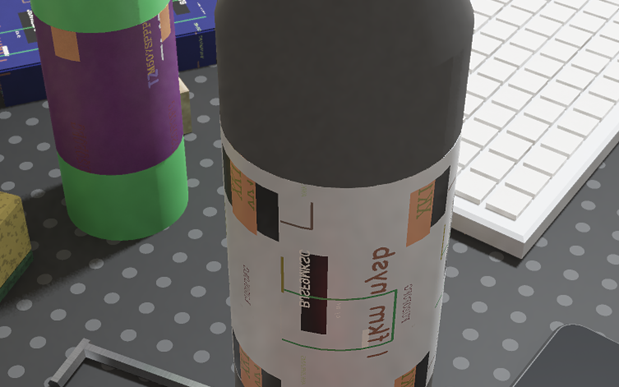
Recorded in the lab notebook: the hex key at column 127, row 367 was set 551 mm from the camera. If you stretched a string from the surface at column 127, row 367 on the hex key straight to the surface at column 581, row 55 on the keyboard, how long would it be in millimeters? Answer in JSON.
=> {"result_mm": 388}
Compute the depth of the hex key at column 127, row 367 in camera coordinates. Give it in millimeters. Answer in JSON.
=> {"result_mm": 551}
